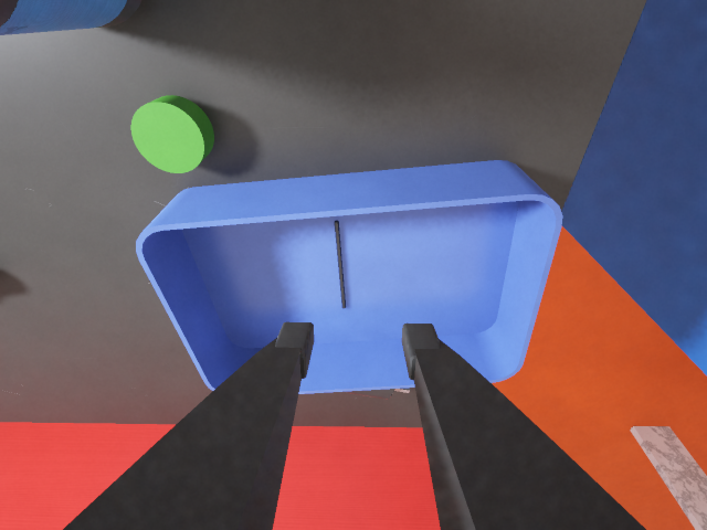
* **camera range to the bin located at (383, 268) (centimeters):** 28.5
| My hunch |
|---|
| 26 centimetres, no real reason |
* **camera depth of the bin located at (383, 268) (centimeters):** 28.5
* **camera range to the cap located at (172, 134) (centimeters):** 20.8
